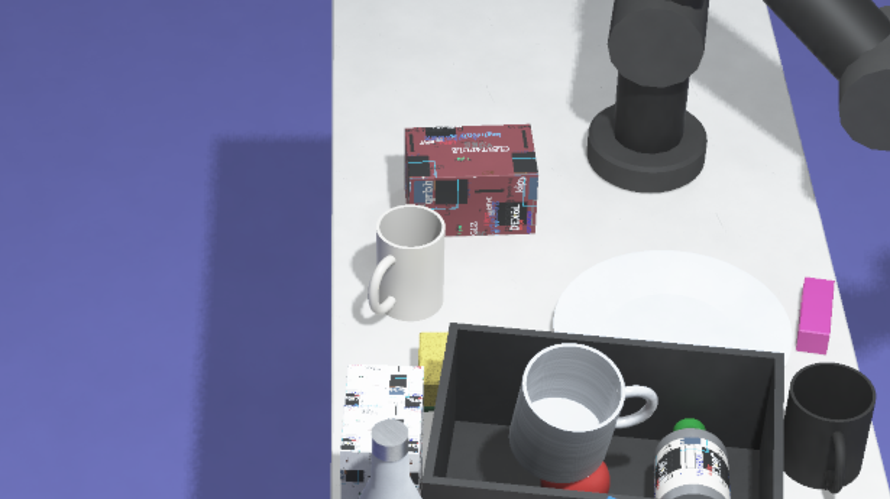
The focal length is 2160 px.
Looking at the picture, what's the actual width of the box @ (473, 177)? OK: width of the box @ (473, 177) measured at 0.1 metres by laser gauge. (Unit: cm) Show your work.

Physical size = 10.0 cm (given)
Answer: 10.0 cm
